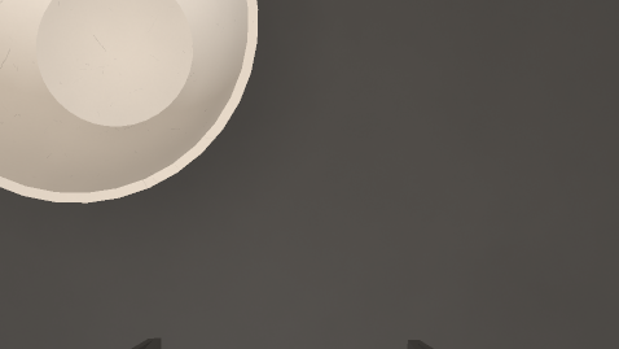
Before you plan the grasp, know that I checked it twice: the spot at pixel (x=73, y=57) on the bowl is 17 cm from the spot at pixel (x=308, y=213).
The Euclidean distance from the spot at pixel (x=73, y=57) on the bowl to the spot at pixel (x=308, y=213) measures 17 cm.
